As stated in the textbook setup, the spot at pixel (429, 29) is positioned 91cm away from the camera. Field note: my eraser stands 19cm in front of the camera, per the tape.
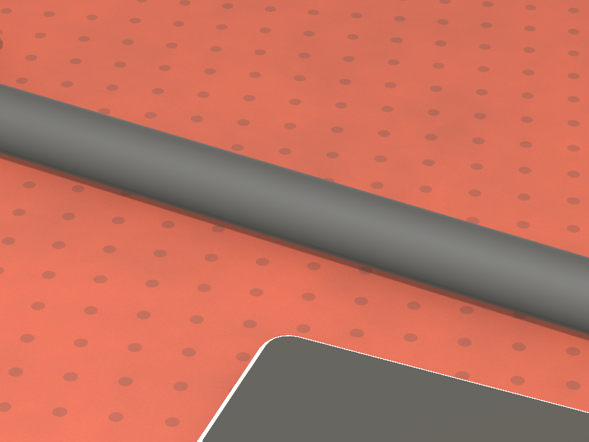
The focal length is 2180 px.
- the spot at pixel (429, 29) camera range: 91cm.
